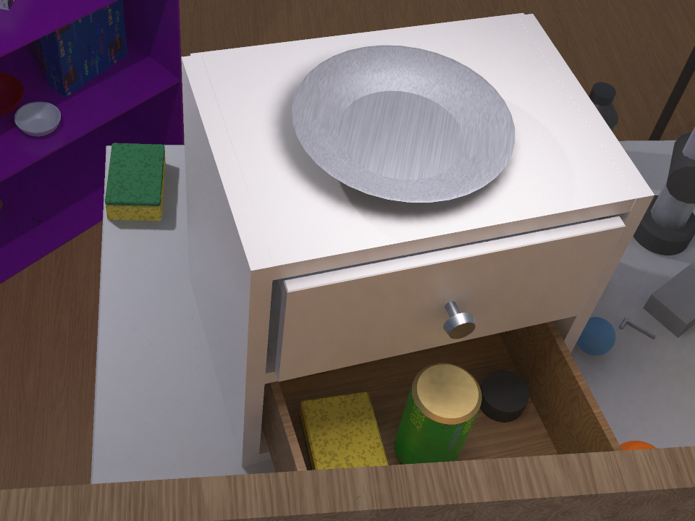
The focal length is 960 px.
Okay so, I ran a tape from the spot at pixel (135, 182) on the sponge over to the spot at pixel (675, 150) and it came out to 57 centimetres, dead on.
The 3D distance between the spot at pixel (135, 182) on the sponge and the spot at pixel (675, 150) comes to 57 centimetres.
